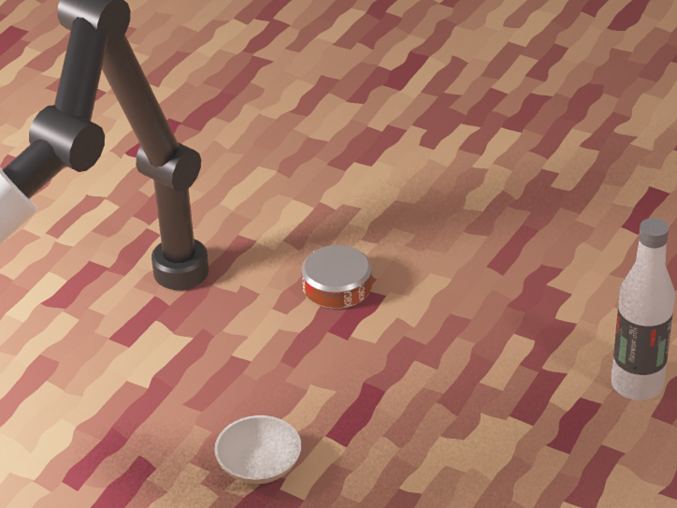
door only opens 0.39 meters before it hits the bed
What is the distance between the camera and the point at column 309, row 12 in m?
I'd estimate 2.68 meters.
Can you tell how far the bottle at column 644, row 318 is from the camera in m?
1.97 meters from the camera.
